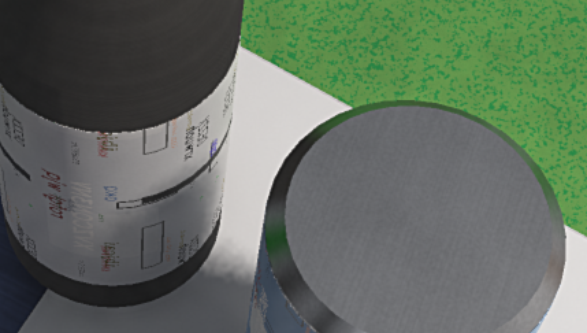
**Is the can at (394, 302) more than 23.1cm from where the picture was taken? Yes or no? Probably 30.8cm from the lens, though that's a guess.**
yes

